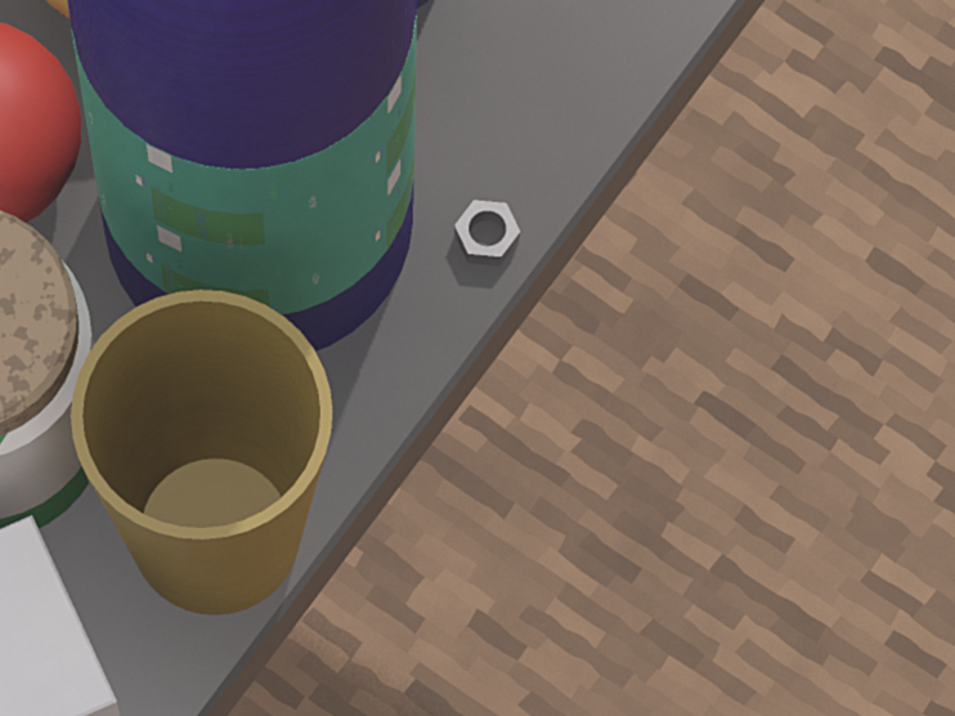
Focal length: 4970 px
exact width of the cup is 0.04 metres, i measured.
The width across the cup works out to 0.04 metres.
